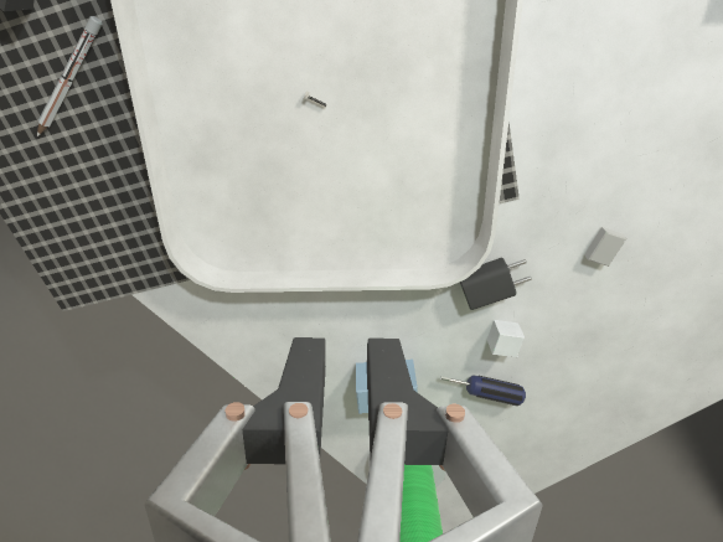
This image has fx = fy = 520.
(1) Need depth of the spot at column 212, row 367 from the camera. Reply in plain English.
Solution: About 133 cm.
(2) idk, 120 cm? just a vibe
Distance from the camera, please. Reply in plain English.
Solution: About 133 cm from the camera.
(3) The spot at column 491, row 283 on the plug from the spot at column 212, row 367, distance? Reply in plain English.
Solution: Around 102 cm, point to point.
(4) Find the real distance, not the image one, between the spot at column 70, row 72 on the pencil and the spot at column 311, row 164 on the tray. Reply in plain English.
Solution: Roughly 20 cm in a straight line.
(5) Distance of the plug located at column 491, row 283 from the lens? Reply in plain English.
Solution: Depth: 47 cm.
